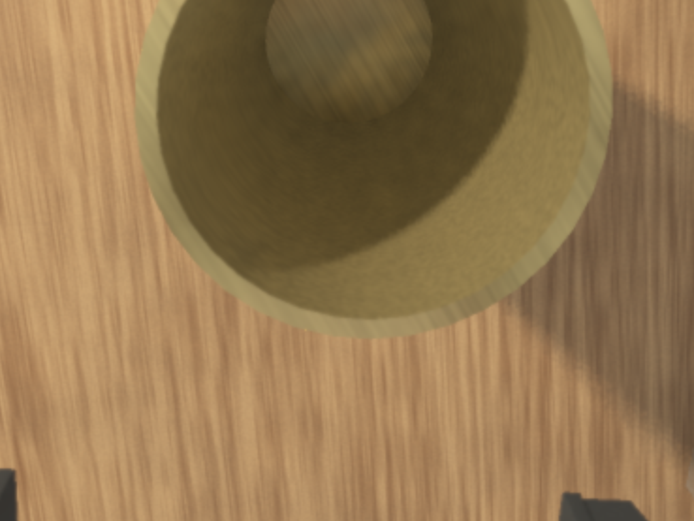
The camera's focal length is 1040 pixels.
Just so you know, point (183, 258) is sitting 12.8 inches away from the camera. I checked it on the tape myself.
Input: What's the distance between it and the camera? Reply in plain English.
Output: In camera coordinates, point (183, 258) has a depth of 12.8 inches.
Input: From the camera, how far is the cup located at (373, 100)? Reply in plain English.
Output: The cup located at (373, 100) is at a depth of 12.1 inches.
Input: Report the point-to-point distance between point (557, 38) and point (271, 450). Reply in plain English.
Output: Taking depth into account, point (557, 38) and point (271, 450) are 7.9 inches apart.
